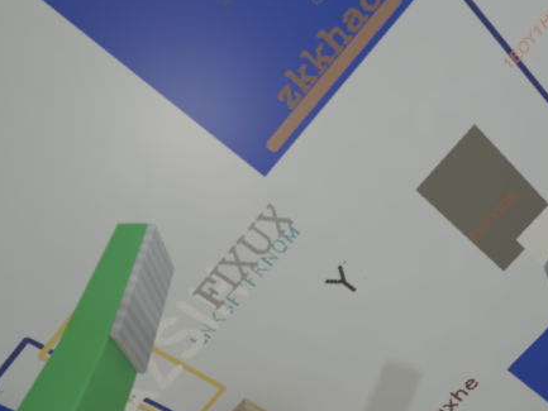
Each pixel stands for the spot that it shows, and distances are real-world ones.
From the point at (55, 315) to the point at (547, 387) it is 17.8 centimetres.
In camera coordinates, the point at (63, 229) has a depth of 12.9 centimetres.
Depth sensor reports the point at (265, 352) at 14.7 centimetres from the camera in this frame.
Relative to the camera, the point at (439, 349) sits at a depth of 15.5 centimetres.
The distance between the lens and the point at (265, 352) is 14.7 centimetres.
